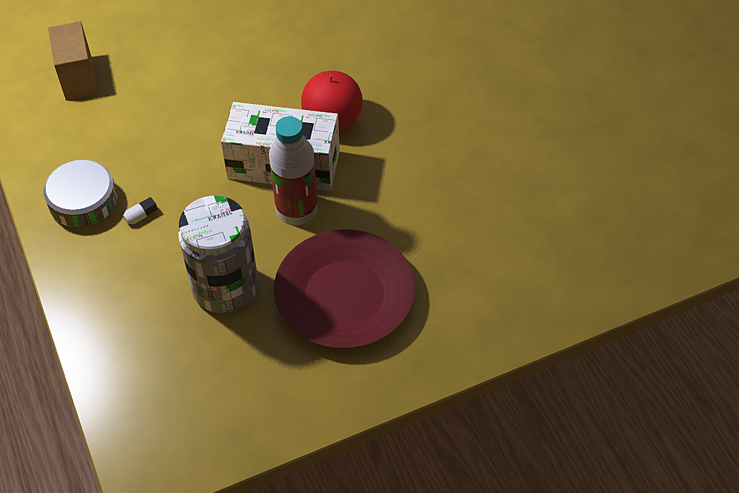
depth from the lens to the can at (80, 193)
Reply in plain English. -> Roughly 1.352 m.
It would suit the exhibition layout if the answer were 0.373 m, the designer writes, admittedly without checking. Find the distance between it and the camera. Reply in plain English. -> The camera is 1.352 m from the can at (80, 193).
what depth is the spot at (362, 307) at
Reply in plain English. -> Maybe 1.292 m.
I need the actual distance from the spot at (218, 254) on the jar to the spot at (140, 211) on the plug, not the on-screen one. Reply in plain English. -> It's about 0.207 m.
